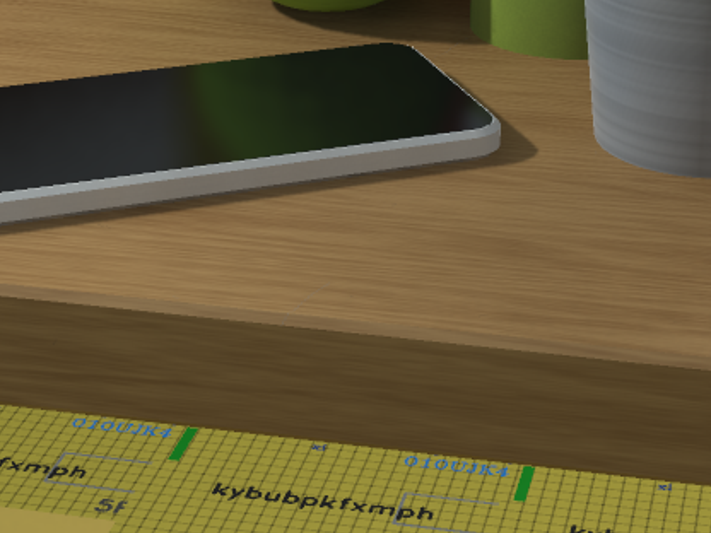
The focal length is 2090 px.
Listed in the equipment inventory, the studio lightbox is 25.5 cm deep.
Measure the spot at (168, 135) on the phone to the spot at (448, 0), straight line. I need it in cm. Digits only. 15.2
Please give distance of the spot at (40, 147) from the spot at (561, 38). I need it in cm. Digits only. 15.9
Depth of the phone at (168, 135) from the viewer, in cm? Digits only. 50.9
